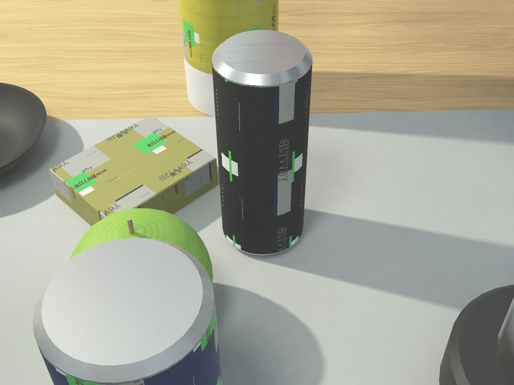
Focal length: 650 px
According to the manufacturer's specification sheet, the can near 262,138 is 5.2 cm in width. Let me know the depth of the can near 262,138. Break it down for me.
Actual span = 5.2 cm, as given
Edge pixels: (217, 142), (307, 142)
Span in the image = 307 − 217 = 90 px
Distance = focal length × actual span ÷ span in the image = 650 × 5.2 ÷ 90 = 37.6 cm
